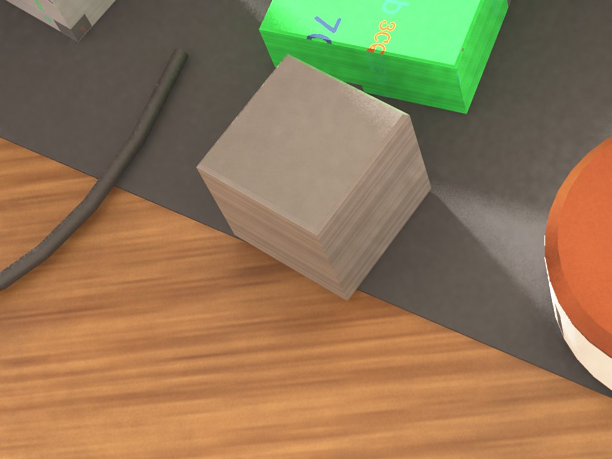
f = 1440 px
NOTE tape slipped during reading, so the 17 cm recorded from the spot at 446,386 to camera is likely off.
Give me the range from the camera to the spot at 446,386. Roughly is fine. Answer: 44 cm
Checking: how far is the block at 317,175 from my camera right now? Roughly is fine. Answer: 42 cm
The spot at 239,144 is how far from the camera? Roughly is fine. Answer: 44 cm
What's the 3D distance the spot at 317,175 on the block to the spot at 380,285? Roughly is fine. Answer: 5 cm
